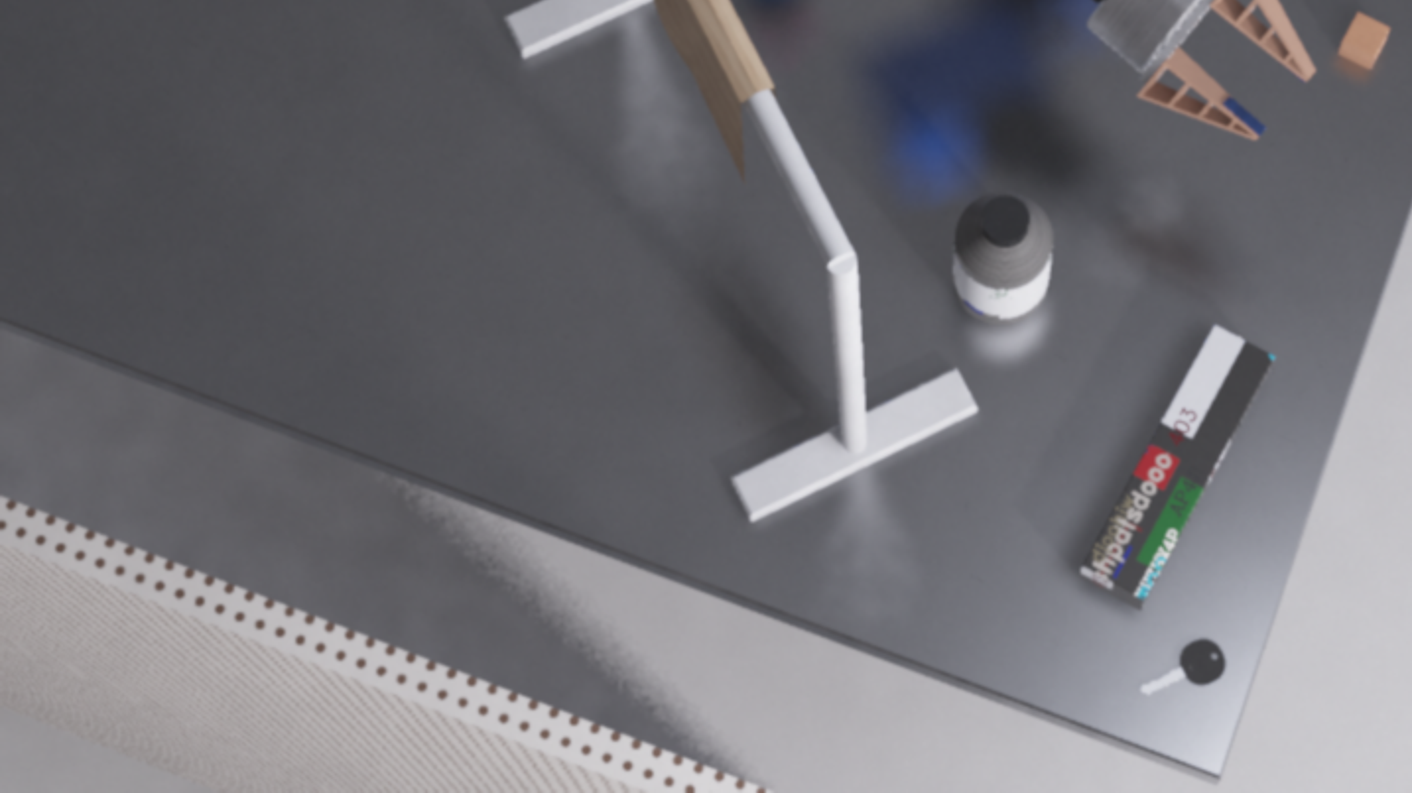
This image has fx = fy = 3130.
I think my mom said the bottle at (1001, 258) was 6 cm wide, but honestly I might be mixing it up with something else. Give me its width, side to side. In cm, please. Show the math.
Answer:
Distance from the camera ≈ 194.6 cm
Opposite edges: (954, 253), (1048, 261)
Size in the image = √((1048 − 954)² + (261 − 253)²) = 94 px
True size = distance from the camera × size in the image ÷ focal length = 194.6 × 94 ÷ 3130 = 5.8 cm
